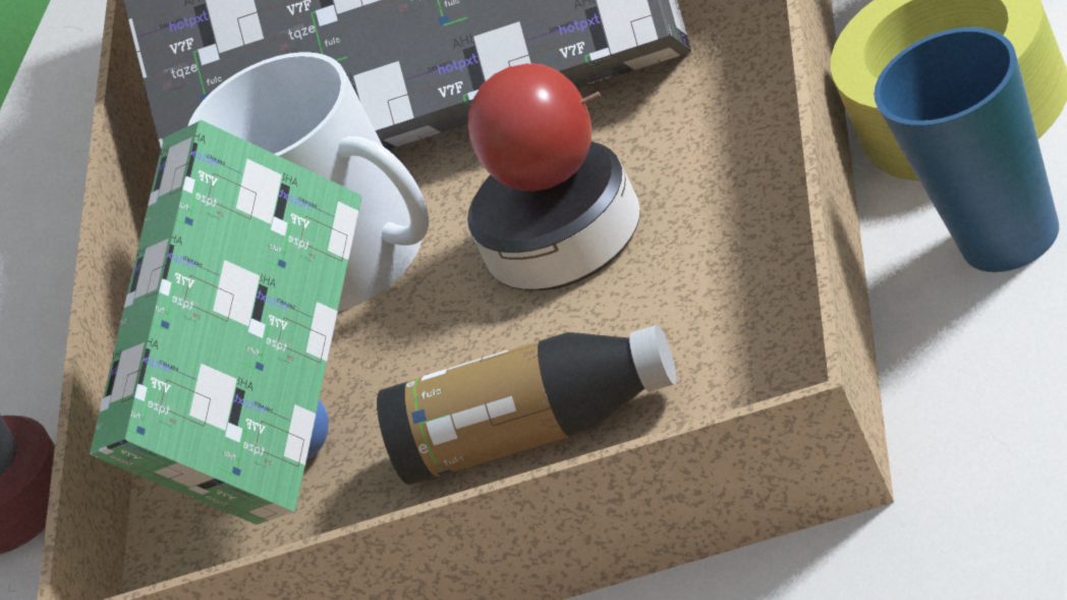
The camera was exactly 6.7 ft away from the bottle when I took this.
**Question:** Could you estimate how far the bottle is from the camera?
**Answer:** 6.7 ft.

